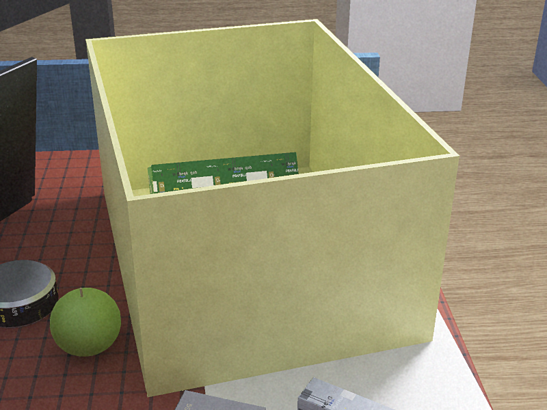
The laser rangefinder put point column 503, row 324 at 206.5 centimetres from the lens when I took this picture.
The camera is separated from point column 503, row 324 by 206.5 centimetres.
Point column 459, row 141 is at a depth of 296.9 centimetres.
